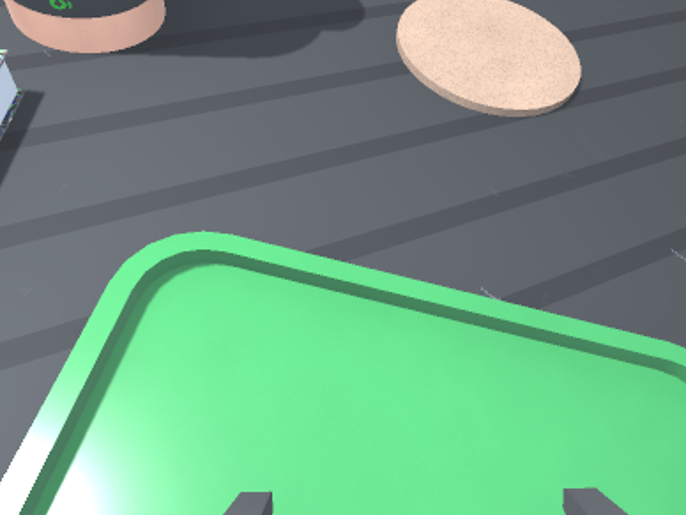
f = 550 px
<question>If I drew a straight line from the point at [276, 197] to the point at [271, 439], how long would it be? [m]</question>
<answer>0.095</answer>
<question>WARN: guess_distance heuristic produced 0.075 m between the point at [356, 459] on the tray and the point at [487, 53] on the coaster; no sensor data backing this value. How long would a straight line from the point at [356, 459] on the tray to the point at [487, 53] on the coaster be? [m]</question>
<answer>0.211</answer>
